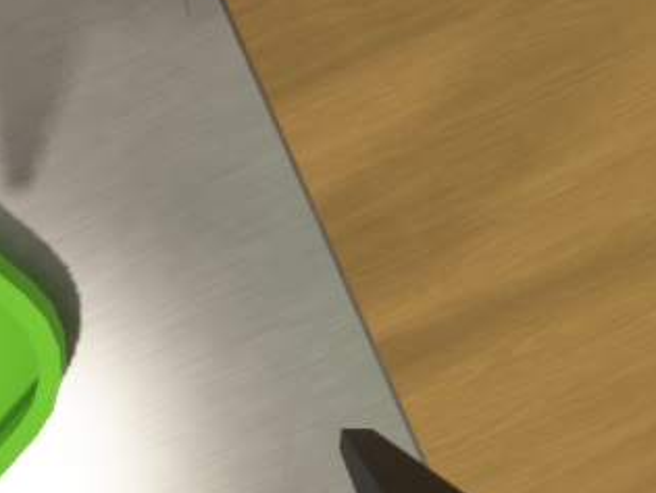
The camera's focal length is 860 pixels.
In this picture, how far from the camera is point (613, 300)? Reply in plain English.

The range from the camera to point (613, 300) is 1234 mm.

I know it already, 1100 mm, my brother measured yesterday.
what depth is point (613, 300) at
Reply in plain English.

The camera sees point (613, 300) at a depth of 1100 mm.

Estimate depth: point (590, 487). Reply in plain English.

The camera sees point (590, 487) at a depth of 1128 mm.

